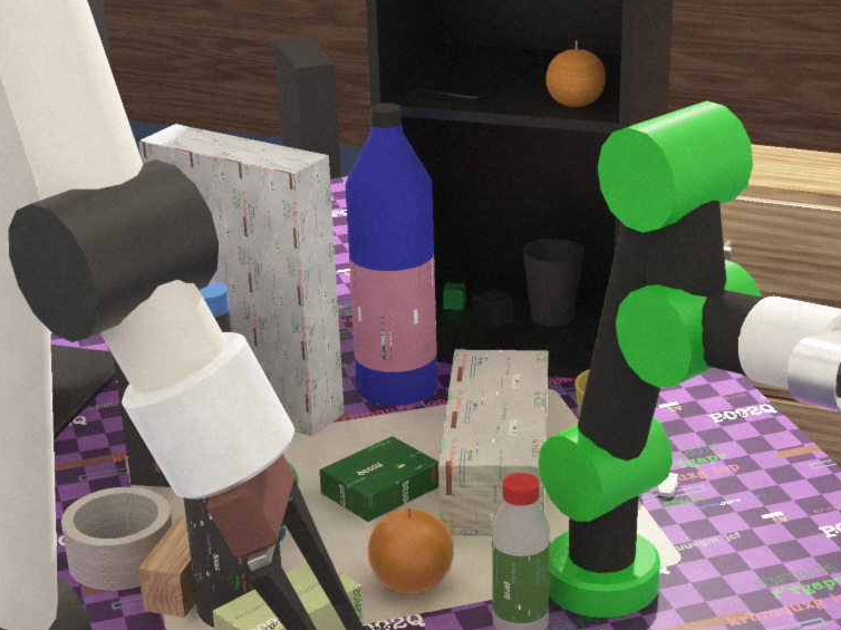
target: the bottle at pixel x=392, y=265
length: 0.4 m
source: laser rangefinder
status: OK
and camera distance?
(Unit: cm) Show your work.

Real span: about 40.0 cm (your figure)
Endpoints: (384, 103), (400, 403)
Apparent span = sqrt((400 - 384)^2 + (403 - 103)^2) = 300 px
Focal length: about 1630 px
Depth = focal length * real span / apparent span = 1630 * 40.0 / 300 = 217.3 cm
